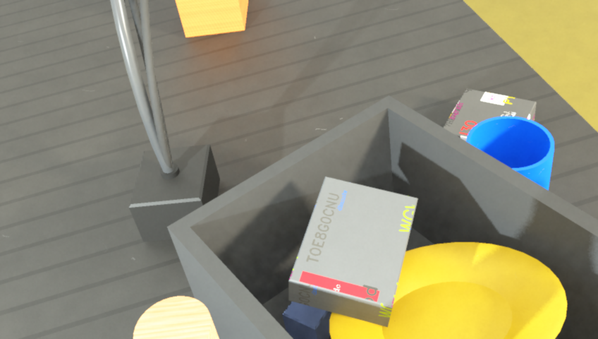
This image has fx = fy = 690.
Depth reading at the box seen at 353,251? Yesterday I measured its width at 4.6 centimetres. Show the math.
Real size = 4.6 cm (your figure)
Edge pixels: (303, 239), (402, 262)
Size in the image = √((402 - 303)² + (262 - 239)²) = 102 px
Depth = focal length · real size / size in the image = 690 · 4.6 / 102 = 31.1 cm
